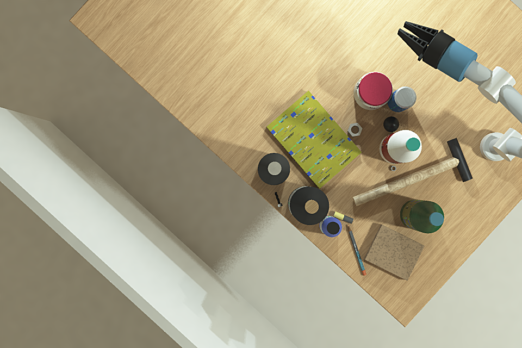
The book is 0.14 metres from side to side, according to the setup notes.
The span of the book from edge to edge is 0.14 metres.
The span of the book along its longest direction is 0.2 metres.
